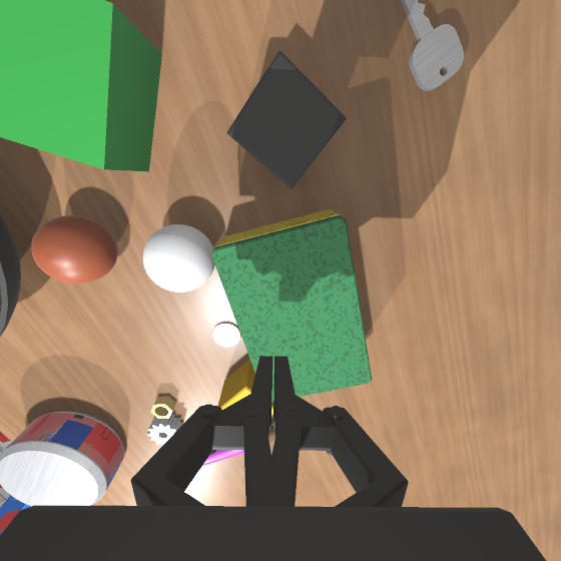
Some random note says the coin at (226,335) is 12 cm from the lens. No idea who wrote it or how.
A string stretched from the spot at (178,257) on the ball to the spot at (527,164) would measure 20.9 cm.
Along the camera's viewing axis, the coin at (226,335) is 19.4 cm out.
